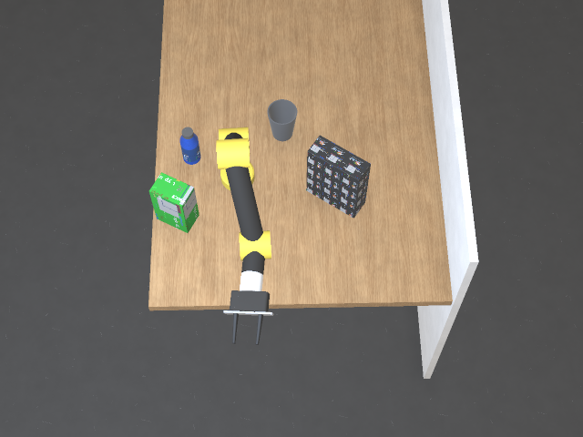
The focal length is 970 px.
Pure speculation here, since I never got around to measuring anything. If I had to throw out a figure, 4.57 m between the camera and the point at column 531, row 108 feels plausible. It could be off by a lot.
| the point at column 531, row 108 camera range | 3.44 m |
